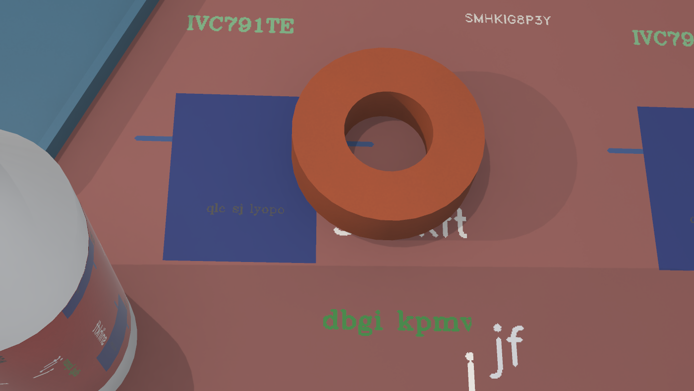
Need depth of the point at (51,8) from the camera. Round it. approx. 38 centimeters
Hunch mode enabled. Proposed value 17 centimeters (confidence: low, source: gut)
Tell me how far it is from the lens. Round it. approx. 38 centimeters
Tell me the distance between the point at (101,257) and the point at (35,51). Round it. approx. 13 centimeters
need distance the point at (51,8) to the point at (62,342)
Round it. approx. 17 centimeters
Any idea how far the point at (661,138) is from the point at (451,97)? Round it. approx. 9 centimeters
